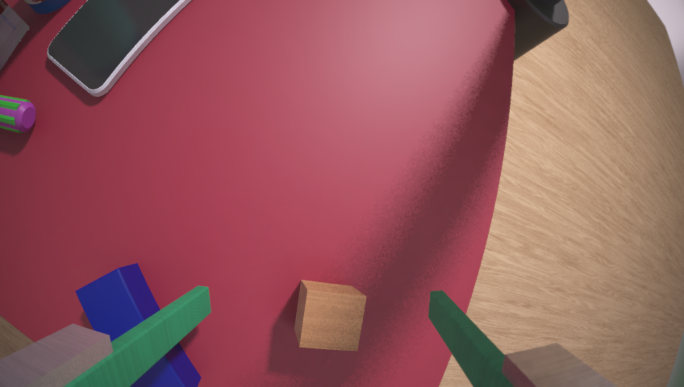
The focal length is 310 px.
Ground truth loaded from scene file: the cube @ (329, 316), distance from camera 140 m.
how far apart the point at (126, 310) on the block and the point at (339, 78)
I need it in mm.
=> roughly 173 mm
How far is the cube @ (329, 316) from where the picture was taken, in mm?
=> Roughly 135 mm. The 140 m figure must have the wrong number or unit.
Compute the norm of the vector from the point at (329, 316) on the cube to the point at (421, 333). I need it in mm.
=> Estimated: 73 mm.
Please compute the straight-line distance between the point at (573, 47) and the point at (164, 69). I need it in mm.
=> Somewhere around 2123 mm.
